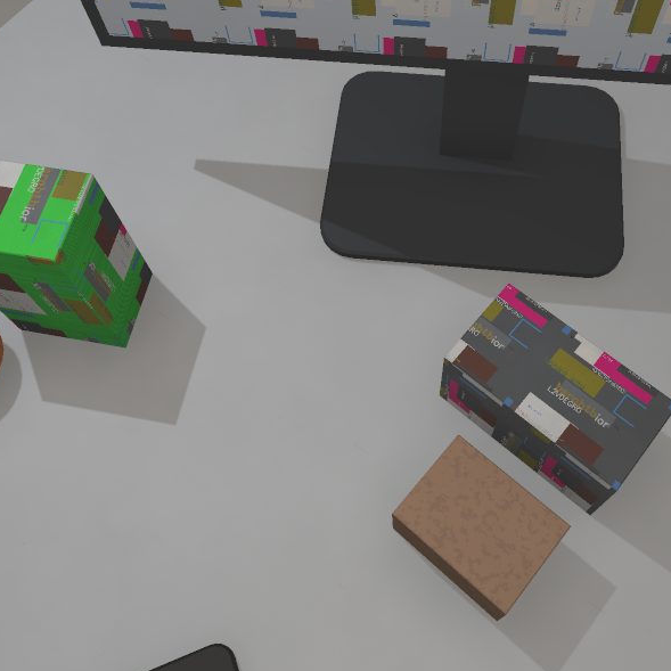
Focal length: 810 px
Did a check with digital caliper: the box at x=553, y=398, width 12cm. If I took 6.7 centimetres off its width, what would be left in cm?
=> 5.3 centimetres
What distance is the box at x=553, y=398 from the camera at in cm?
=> 46.4 centimetres
